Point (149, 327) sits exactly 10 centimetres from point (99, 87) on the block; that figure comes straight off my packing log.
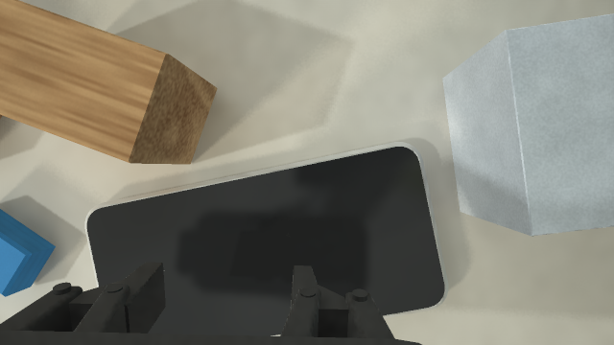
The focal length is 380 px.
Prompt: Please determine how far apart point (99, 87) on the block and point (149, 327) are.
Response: 10 centimetres

